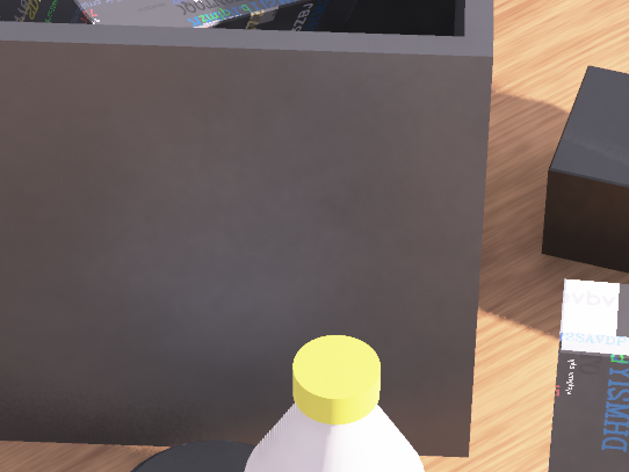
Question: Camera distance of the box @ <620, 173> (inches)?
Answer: The camera is 56 inches from the box @ <620, 173>.

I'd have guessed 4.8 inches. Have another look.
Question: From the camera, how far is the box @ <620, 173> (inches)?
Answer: It's 56 inches away.

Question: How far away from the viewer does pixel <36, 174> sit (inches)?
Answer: Approximately 50.1 inches.

